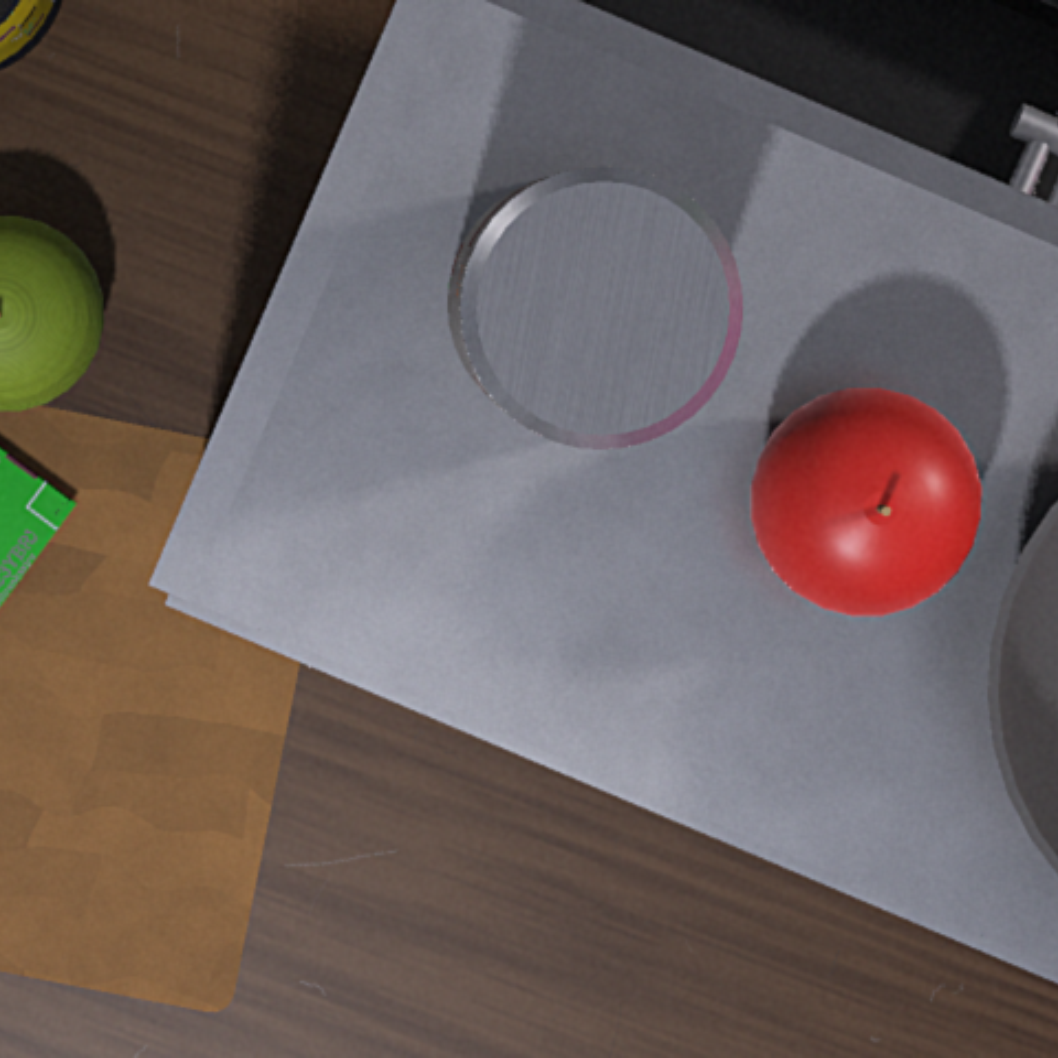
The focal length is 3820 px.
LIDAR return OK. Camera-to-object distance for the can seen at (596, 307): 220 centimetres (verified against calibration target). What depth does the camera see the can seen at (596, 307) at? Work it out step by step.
Depth = 220.0 cm, as given
So the depth is 220.0 cm.
